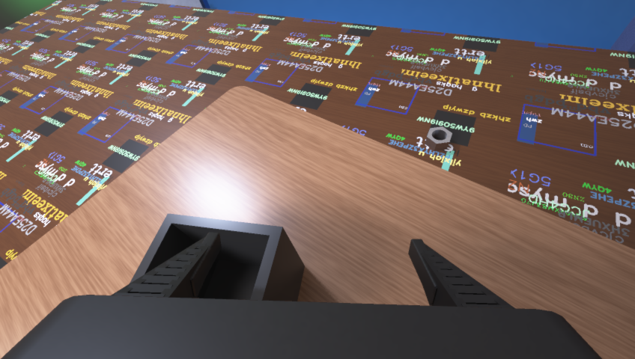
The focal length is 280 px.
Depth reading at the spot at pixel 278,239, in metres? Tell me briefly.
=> Roughly 0.146 metres from the viewpoint.
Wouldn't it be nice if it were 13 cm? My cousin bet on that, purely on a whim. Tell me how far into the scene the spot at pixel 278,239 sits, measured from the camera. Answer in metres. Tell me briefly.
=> The depth is 0.146 metres.
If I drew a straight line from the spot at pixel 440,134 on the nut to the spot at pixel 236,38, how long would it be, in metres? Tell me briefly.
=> Around 0.345 metres.
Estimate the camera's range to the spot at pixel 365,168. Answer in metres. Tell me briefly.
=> Roughly 0.248 metres from the viewpoint.
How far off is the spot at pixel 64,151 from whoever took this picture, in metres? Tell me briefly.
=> Around 0.326 metres.
